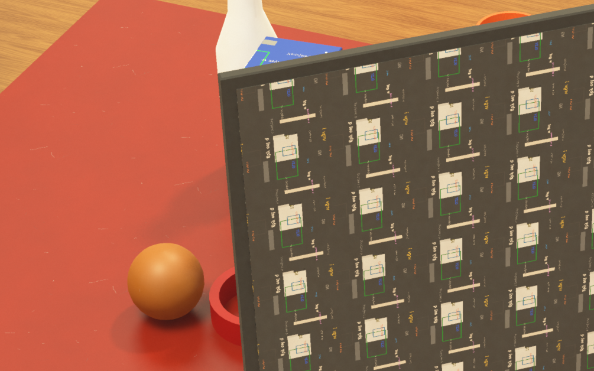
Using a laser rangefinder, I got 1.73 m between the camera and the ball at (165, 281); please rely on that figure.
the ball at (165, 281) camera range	1.73 m
